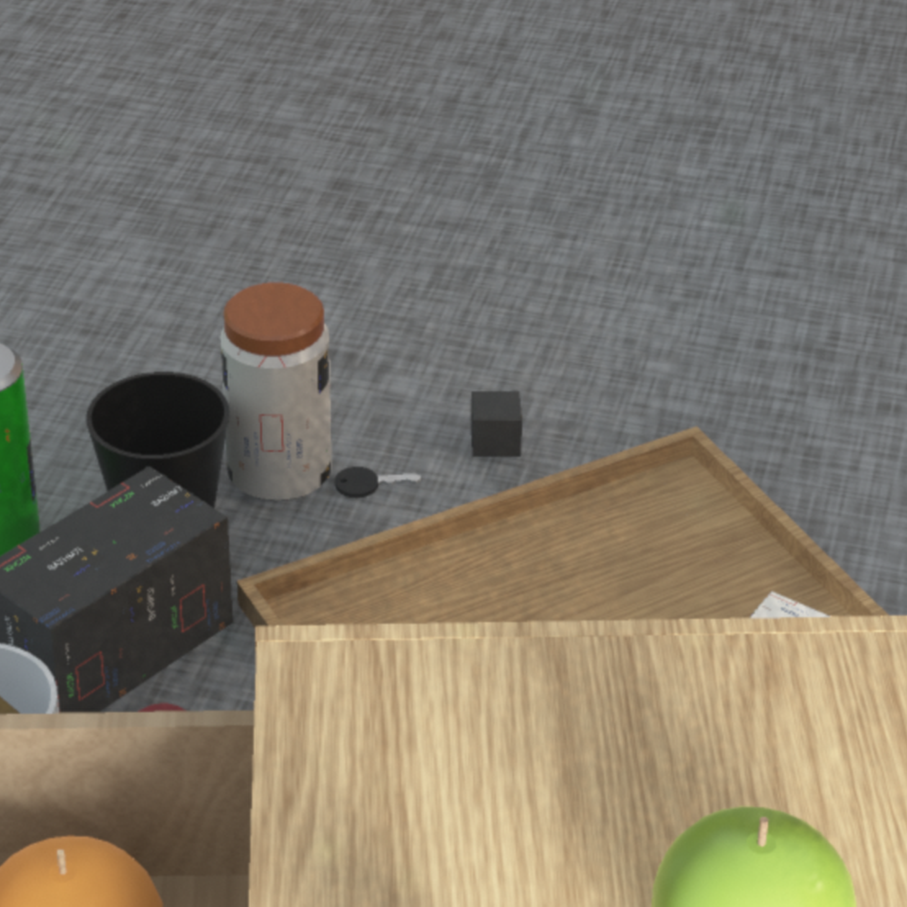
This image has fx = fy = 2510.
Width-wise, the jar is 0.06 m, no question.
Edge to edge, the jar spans 0.06 m.
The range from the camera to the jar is 1.4 m.
